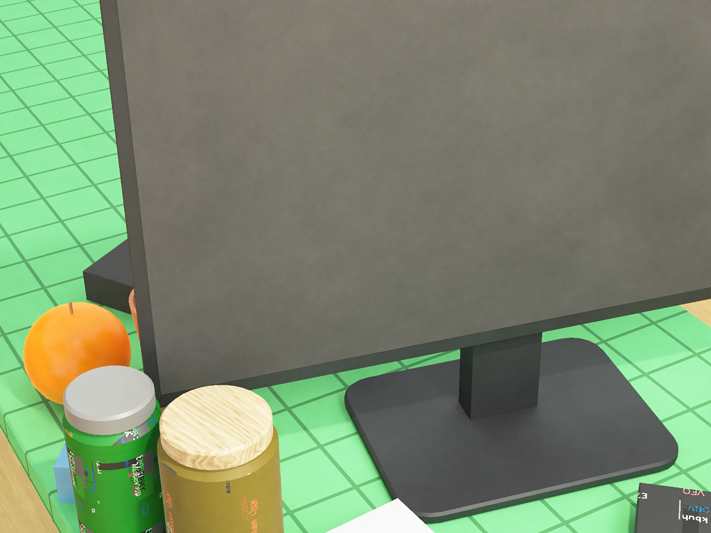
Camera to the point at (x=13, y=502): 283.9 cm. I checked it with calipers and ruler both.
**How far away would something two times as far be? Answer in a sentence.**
That comes to 567.8 cm.

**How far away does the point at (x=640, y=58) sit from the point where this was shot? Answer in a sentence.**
The camera sees the point at (x=640, y=58) at a depth of 124.6 cm.

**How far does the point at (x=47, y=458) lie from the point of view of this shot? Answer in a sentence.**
The distance from the camera to the point at (x=47, y=458) is 140.7 cm.

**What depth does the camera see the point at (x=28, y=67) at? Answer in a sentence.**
The distance from the camera to the point at (x=28, y=67) is 225.3 cm.

